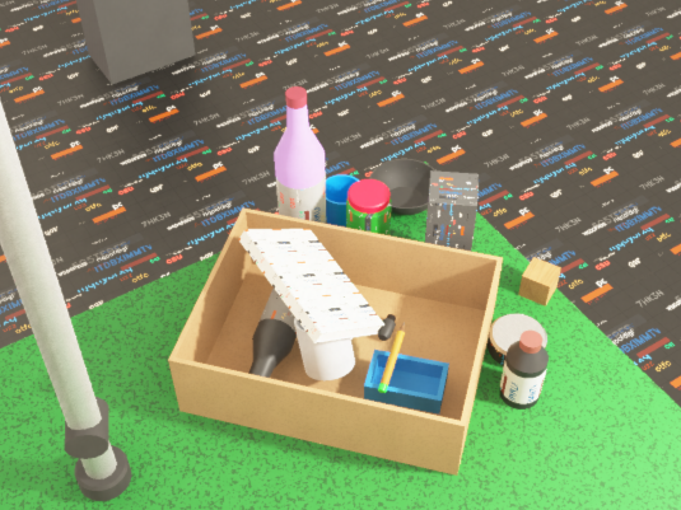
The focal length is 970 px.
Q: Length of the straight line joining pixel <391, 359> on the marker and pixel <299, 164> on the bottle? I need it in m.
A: about 0.32 m
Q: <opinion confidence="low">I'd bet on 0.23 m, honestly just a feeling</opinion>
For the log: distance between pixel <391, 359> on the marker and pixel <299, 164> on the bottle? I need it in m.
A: about 0.32 m
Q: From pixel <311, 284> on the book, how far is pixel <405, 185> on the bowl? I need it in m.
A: about 0.42 m
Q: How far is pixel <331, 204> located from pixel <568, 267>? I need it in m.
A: about 1.41 m
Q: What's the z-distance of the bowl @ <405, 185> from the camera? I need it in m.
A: about 1.69 m
